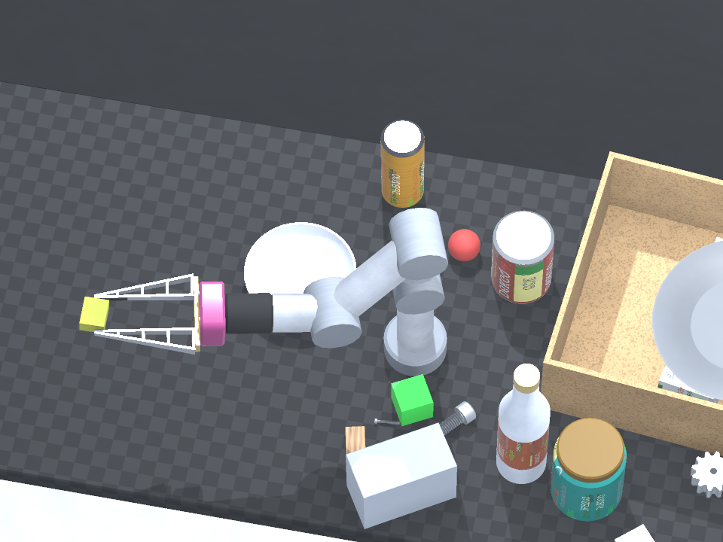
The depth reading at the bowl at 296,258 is 4.4 meters.
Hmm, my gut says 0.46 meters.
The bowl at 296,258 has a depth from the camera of 4.4 meters.
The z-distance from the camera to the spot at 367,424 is 4.29 meters.
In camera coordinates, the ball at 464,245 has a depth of 4.36 meters.
